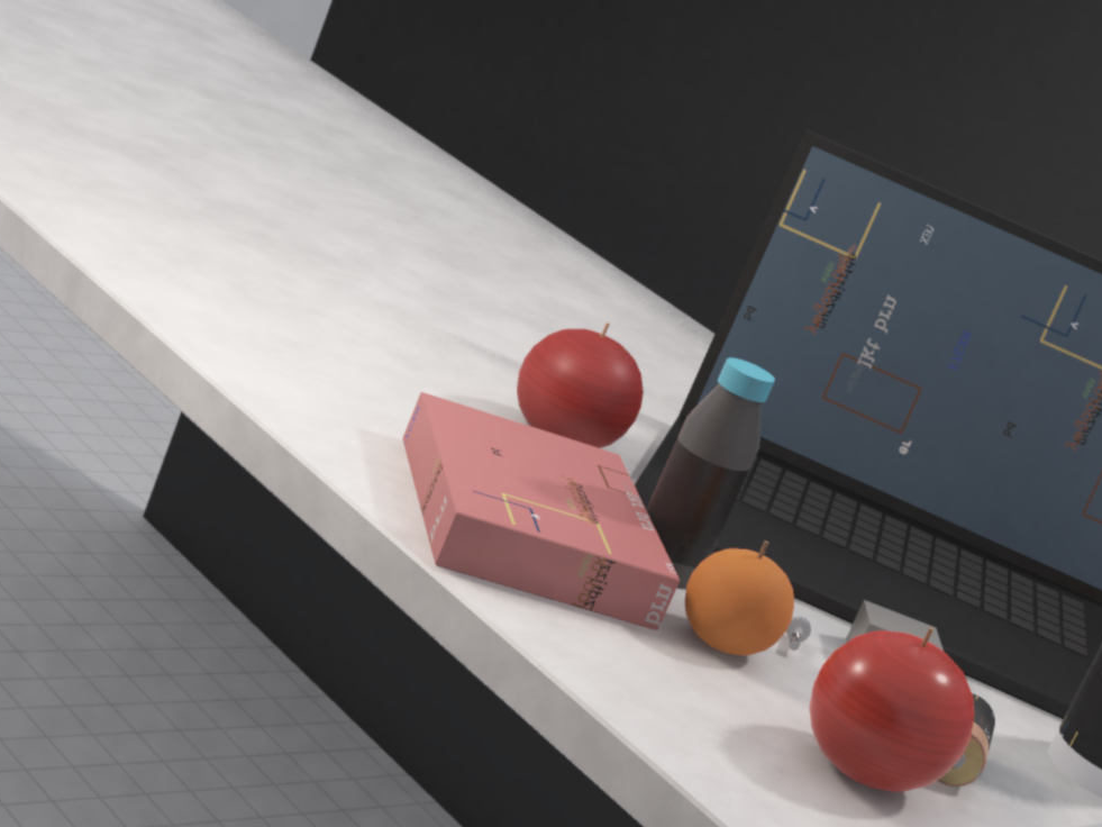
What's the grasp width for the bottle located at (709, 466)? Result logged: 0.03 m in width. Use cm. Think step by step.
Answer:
Real span = 3.0 cm (as stated)
Answer: 3.0 cm
